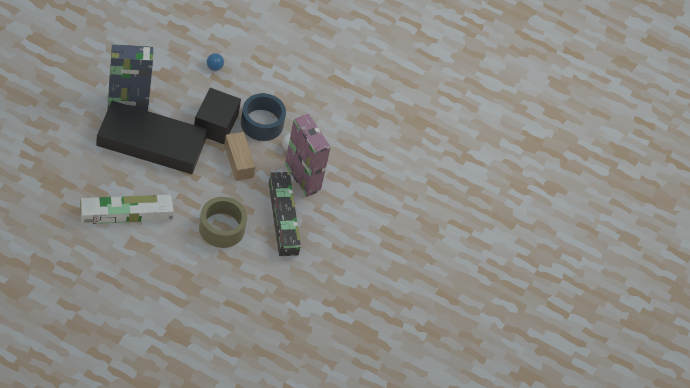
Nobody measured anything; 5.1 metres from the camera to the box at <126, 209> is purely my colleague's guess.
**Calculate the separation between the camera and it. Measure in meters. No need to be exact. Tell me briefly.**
The box at <126, 209> sits 4.3 metres from the camera.

